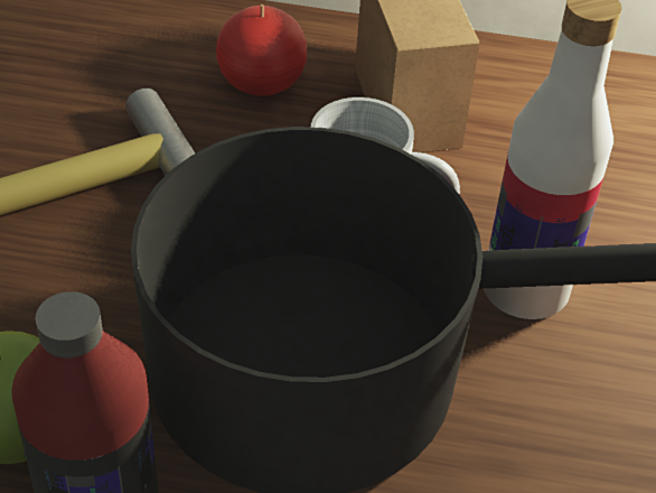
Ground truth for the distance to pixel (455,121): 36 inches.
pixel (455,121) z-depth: 36 inches
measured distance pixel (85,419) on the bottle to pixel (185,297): 9 inches
